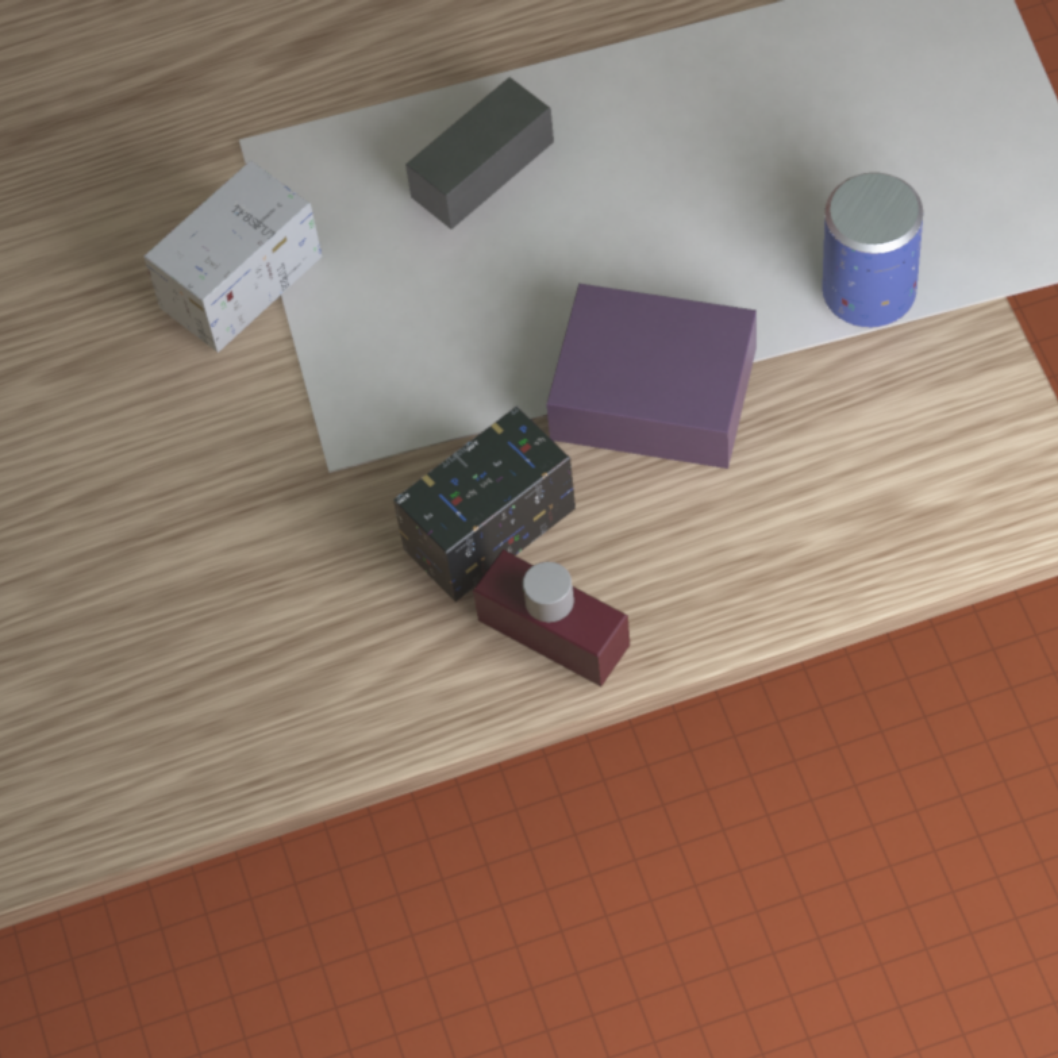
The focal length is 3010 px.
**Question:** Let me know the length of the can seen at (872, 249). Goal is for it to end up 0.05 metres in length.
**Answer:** 0.12 metres.

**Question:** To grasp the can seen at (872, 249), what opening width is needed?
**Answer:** 0.07 metres.

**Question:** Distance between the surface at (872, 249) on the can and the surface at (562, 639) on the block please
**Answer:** 0.38 metres.

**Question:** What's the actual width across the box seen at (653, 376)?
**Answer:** 0.14 metres.

